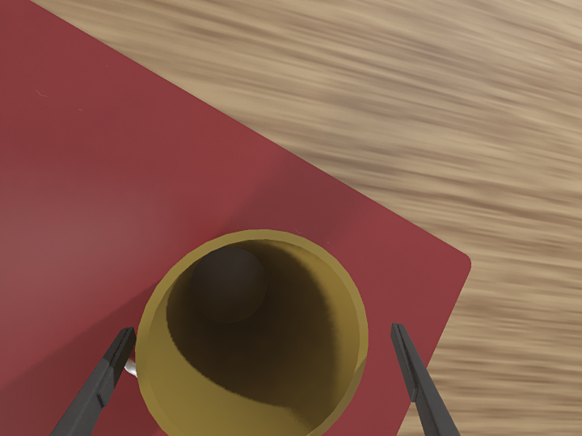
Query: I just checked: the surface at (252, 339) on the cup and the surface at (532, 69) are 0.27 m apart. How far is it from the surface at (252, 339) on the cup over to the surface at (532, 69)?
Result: 0.27 m
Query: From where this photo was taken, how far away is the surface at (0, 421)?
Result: 0.201 m
